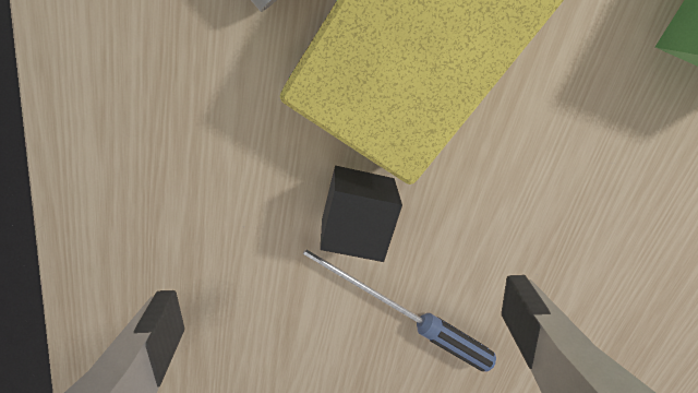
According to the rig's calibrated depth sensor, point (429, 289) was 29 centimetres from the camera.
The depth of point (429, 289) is 29 centimetres.
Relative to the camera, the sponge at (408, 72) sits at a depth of 18.9 centimetres.
